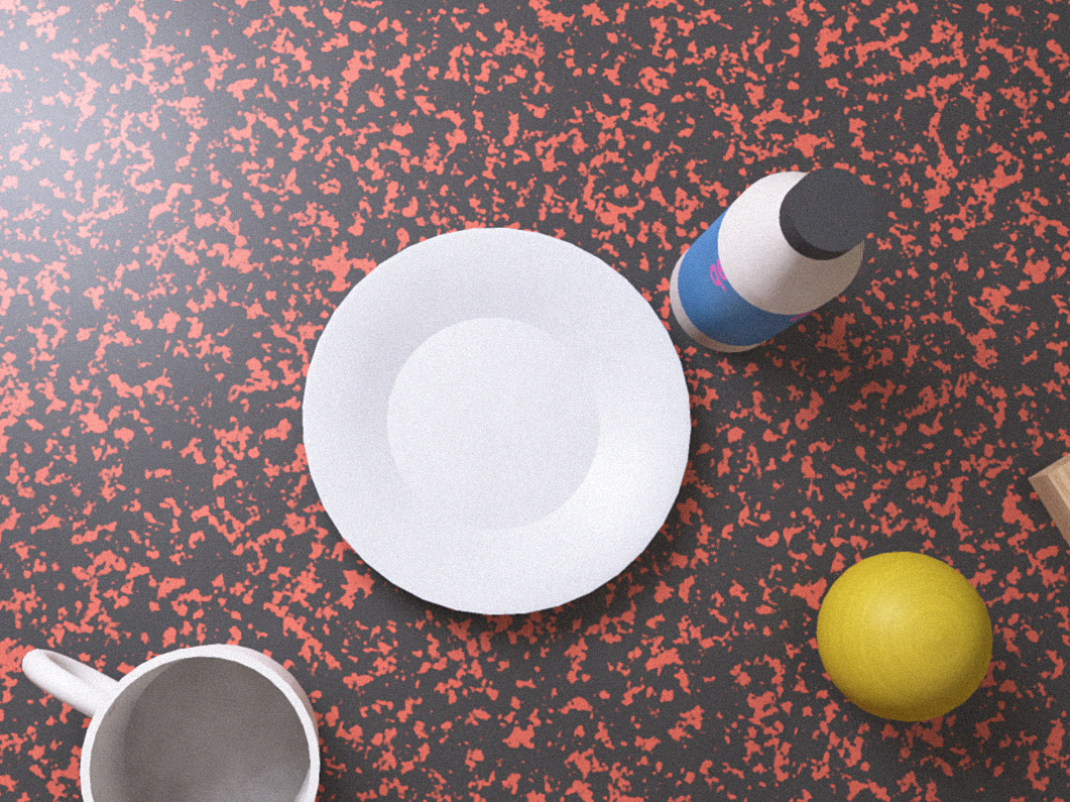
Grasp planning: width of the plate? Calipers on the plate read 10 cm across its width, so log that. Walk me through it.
True span ≈ 10.0 cm (from the question)
So the width is 10.0 cm.
